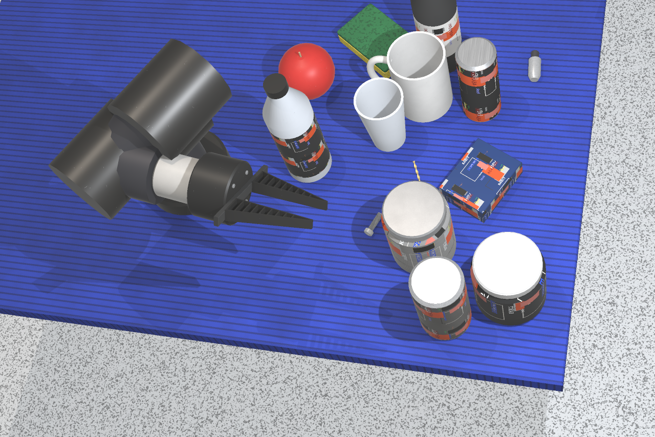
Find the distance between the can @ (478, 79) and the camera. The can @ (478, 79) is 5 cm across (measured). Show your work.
True span ≈ 5.0 cm (from the question)
Opposite edges: (459, 82), (498, 76)
Span in pixels = √((498 - 459)² + (82 - 76)²) = 39 px
Focal length ≈ 1020 px
Distance from the camera = focal length × true span / span in pixels = 1020 × 5.0 / 39 = 130.8 cm
